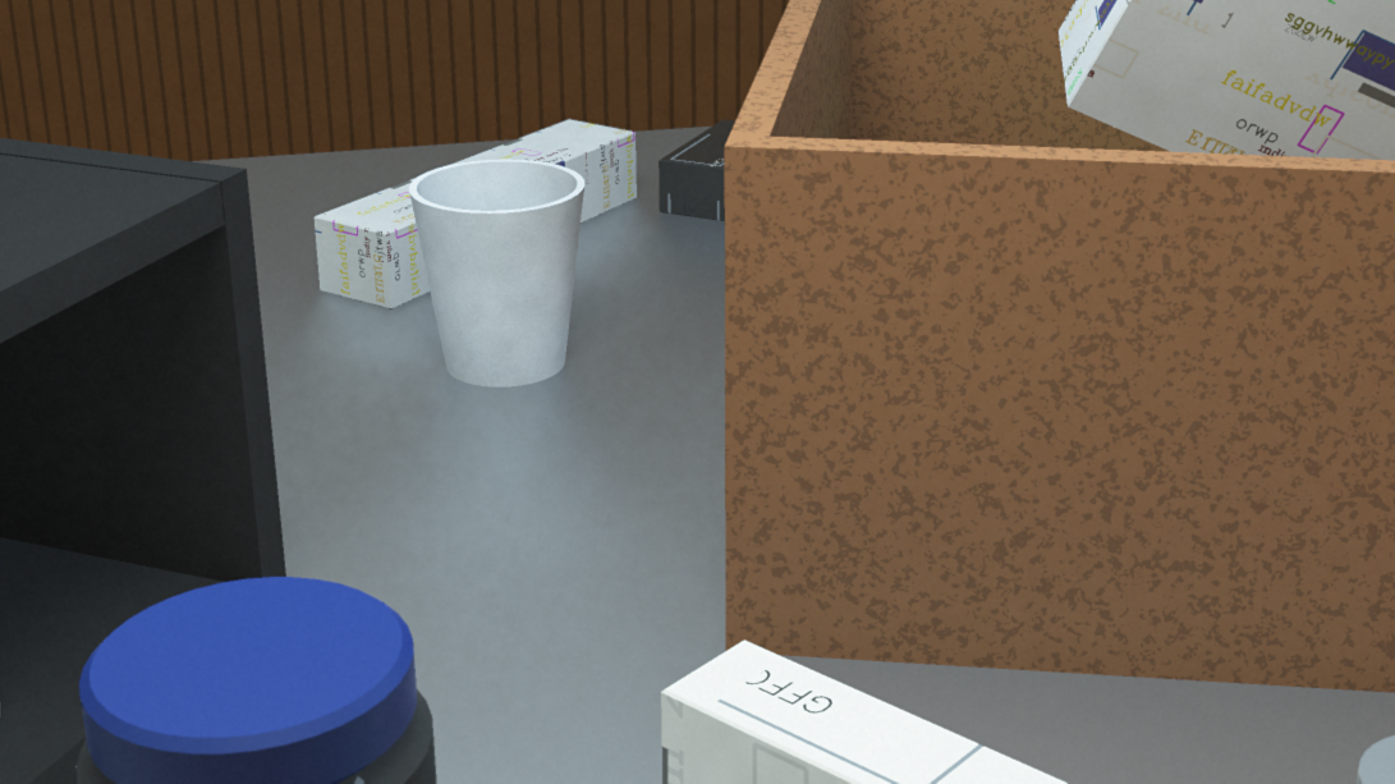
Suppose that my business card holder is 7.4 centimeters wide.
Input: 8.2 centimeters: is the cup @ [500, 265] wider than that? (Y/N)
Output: N
